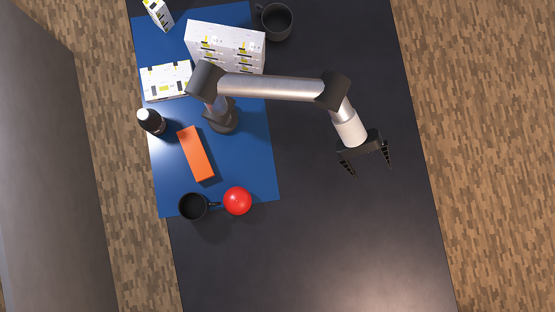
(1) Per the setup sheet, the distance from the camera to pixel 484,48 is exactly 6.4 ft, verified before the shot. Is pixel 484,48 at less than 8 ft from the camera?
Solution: yes
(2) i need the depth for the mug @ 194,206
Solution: 4.4 ft
